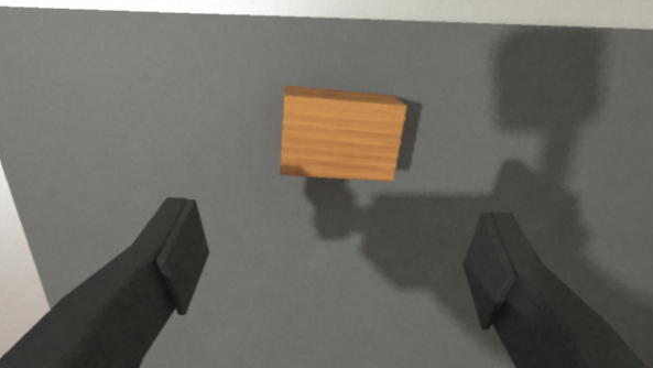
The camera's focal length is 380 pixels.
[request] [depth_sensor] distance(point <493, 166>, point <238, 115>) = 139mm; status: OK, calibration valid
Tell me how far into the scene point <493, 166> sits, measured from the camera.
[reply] The depth is 210mm.
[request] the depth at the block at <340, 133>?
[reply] It's 166mm away.
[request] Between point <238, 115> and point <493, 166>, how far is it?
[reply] The answer is 139mm.
